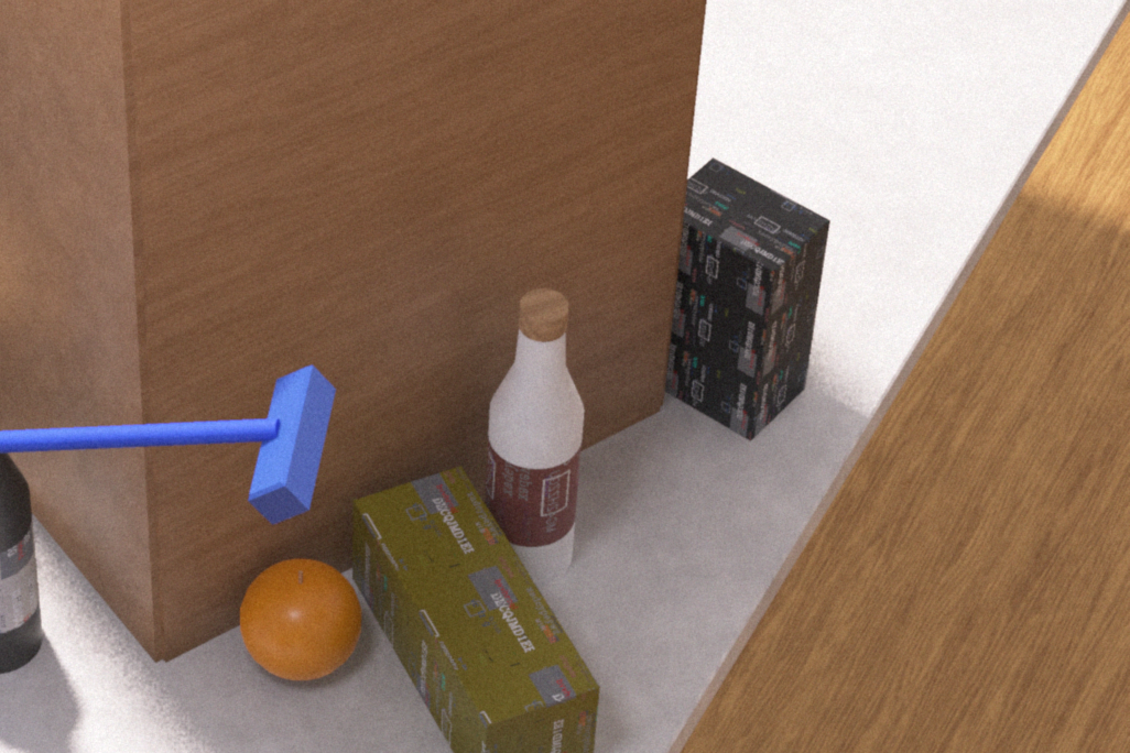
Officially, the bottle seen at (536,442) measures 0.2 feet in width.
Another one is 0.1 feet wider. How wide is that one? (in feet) 0.3 feet
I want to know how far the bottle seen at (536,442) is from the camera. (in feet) 7.1 feet
